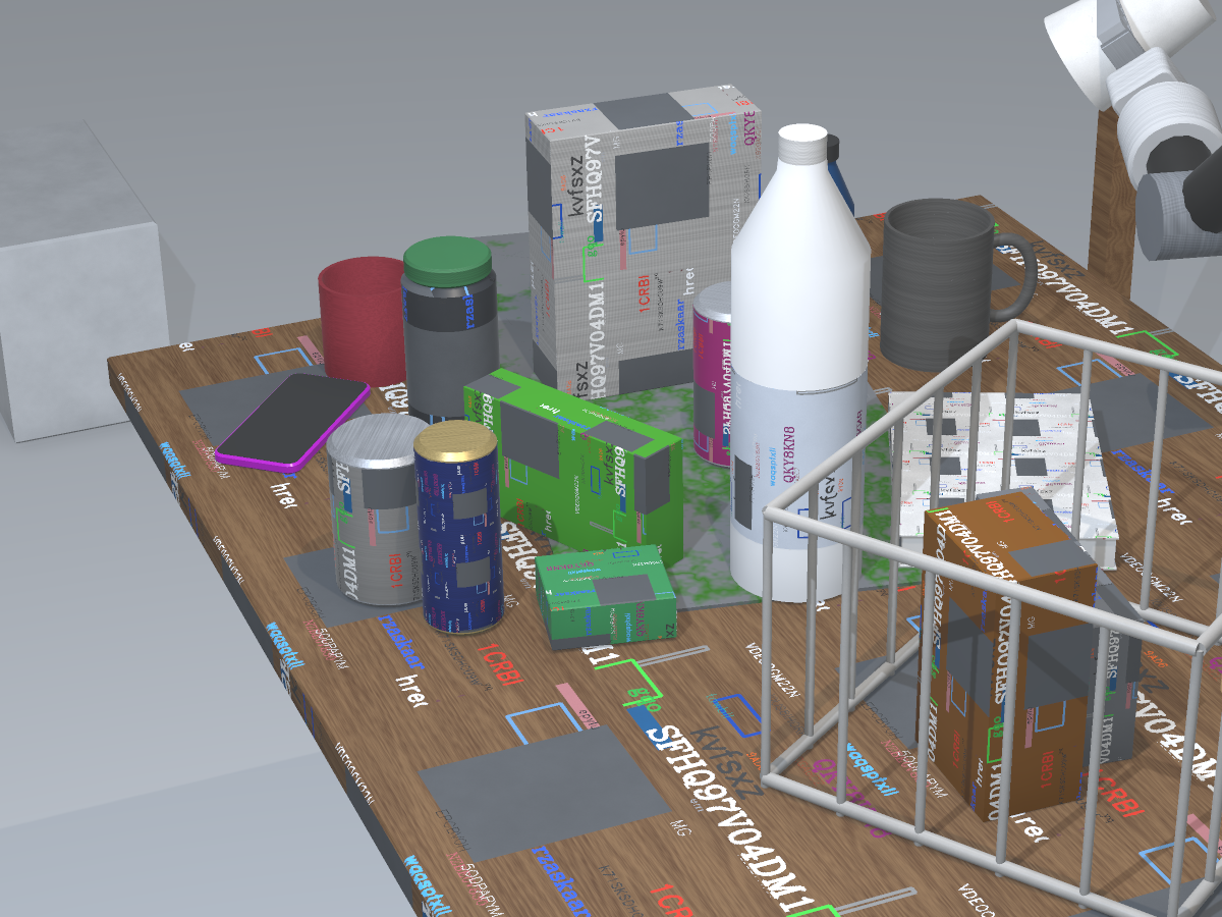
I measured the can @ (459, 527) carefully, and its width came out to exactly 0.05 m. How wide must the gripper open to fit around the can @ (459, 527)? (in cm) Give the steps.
Actual size = 5.0 cm (given)
Answer: 5.0 cm
